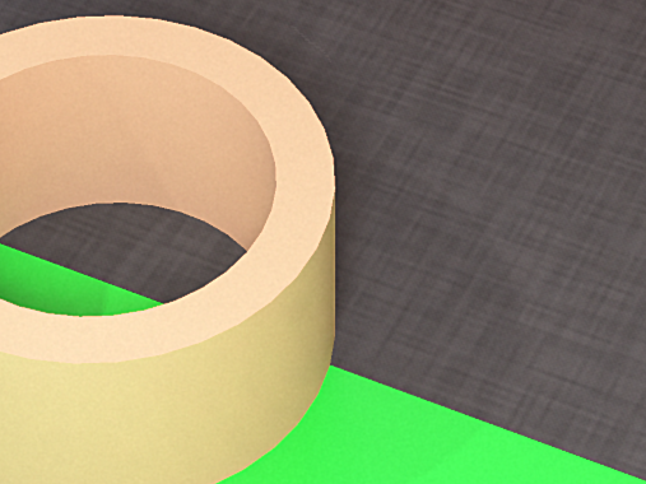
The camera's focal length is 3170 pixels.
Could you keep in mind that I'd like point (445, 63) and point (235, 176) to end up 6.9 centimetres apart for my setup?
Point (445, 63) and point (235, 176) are 7.9 centimetres apart.
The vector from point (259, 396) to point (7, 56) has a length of 9.7 centimetres.
